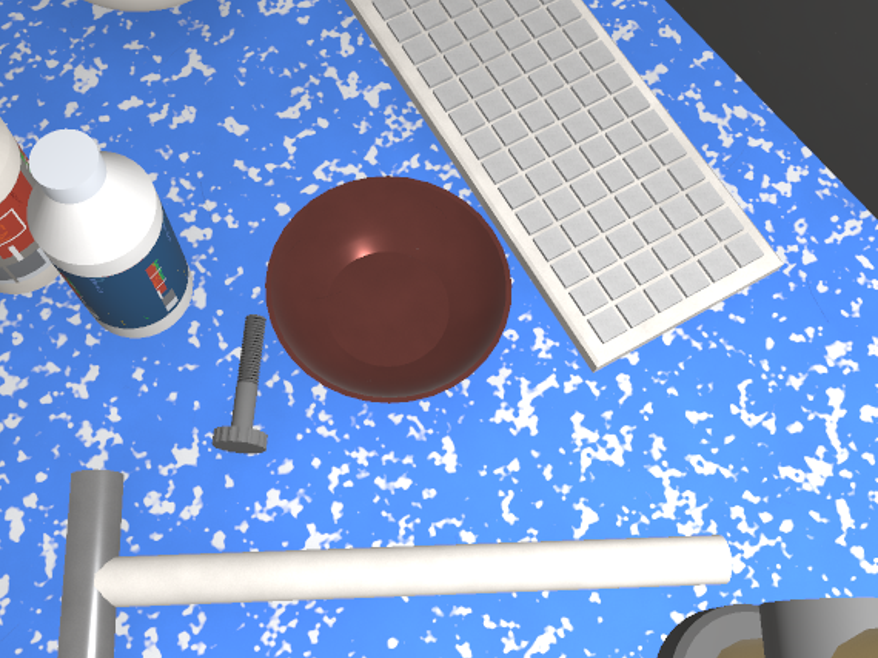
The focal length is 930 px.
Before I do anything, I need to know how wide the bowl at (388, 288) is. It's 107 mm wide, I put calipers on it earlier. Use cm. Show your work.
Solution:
True size = 10.7 cm, as given
No estimate is needed, so the answer is 10.7 cm.
